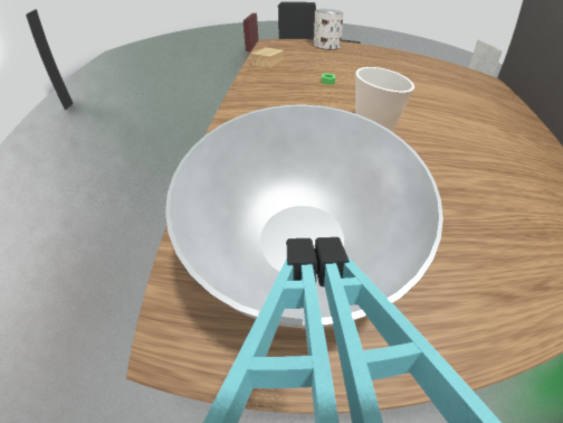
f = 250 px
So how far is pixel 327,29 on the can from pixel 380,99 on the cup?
419 mm
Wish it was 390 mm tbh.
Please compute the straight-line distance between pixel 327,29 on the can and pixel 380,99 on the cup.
419 mm
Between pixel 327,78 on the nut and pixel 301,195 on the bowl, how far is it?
290 mm
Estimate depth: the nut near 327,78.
425 mm
